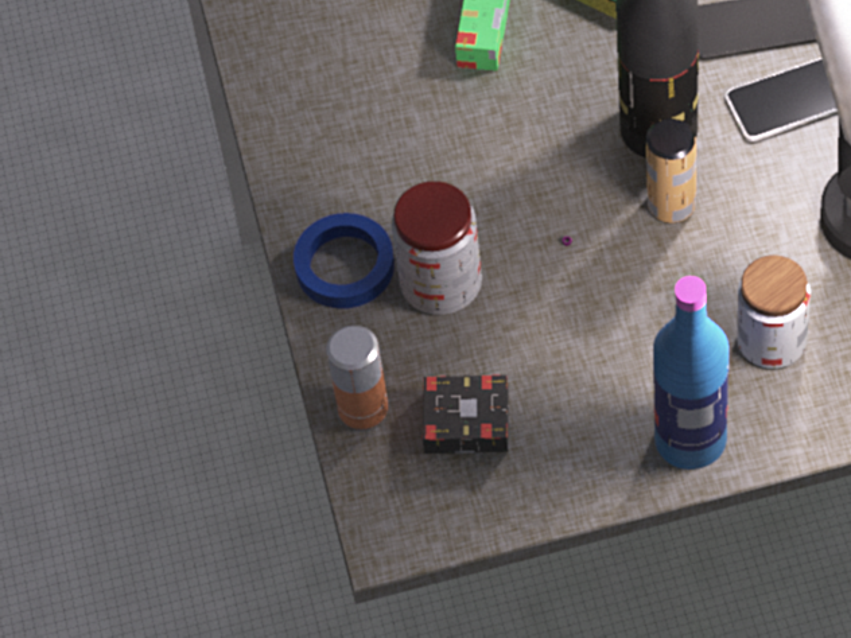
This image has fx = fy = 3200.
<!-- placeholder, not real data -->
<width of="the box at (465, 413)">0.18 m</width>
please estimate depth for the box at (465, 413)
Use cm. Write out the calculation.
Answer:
Actual span ~ 8.9 cm
Edges: (423, 413), (508, 413)
Apparent span = 508 - 423 = 85 px
Distance from the camera = focal length * actual span / apparent span = 3200 * 8.9 / 85 = 335.1 cm
